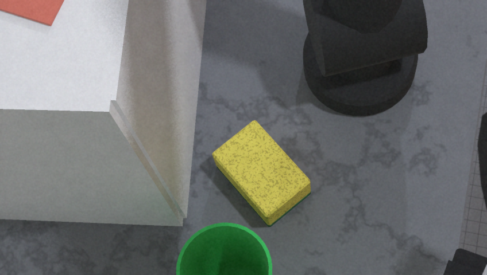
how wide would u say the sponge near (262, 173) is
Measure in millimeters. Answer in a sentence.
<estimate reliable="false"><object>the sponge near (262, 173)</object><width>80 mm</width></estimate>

For the sponge near (262, 173), the width is 59 mm.

